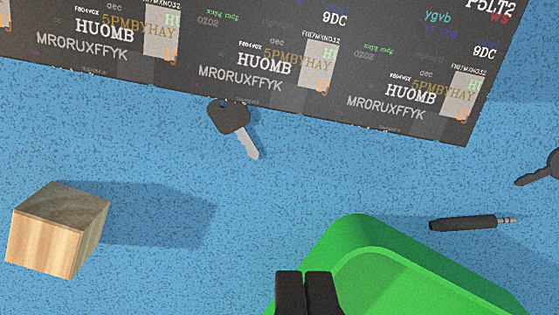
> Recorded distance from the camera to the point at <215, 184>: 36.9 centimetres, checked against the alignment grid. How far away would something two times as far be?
That would be 73.8 centimetres.
